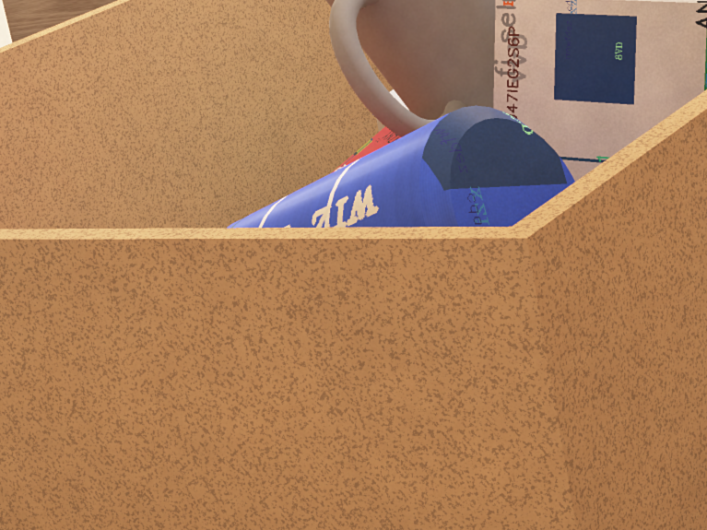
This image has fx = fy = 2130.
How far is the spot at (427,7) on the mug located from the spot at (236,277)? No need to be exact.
24 cm
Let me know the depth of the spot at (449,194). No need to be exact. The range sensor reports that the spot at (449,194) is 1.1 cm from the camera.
1.1 cm can't be right. It looks like about 59 cm.
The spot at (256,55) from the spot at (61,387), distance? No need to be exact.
48 cm
